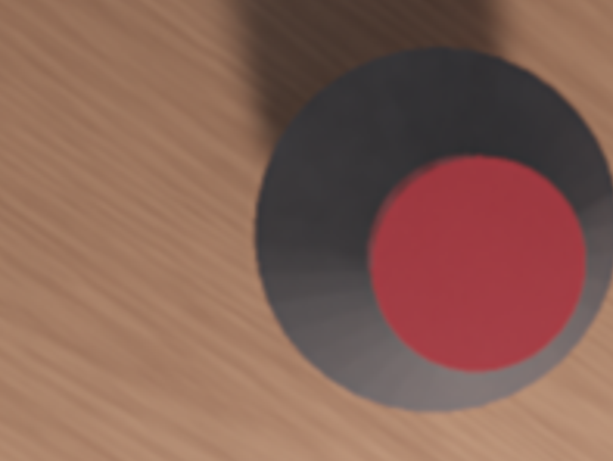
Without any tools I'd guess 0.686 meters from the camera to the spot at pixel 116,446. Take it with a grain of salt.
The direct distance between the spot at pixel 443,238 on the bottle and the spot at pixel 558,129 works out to 0.049 meters.
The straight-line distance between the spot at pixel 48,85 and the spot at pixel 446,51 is 0.148 meters.
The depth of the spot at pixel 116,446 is 0.333 meters.
